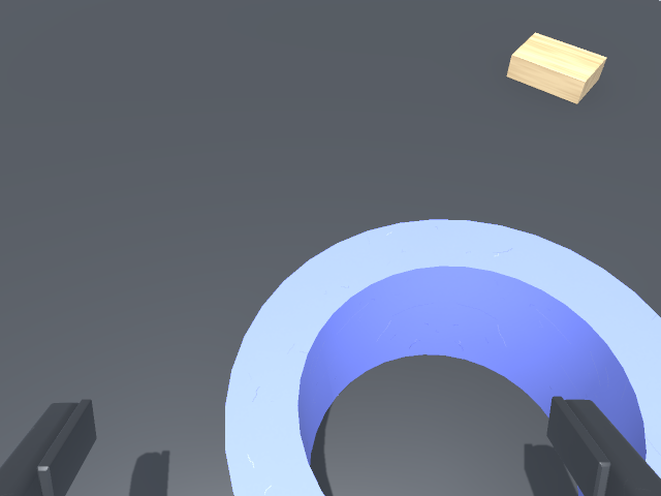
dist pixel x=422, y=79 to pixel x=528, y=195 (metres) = 0.09
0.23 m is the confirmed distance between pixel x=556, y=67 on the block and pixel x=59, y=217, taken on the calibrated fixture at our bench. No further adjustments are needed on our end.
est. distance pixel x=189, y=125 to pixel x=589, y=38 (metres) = 0.21
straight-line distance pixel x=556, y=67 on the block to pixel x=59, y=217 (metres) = 0.23
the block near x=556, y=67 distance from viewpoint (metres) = 0.28
